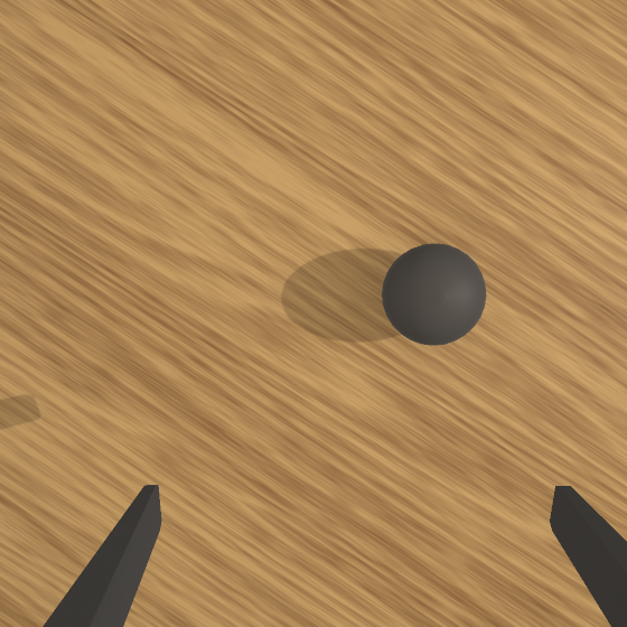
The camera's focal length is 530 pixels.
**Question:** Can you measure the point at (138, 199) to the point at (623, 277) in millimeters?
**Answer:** 210

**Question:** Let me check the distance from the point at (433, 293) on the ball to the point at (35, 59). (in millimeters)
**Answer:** 198

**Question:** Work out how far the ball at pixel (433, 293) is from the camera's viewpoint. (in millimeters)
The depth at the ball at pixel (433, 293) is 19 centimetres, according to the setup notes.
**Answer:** 190

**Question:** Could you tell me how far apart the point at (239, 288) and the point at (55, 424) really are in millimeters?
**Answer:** 108

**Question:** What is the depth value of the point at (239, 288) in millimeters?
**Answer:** 235

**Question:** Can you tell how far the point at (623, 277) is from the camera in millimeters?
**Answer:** 224

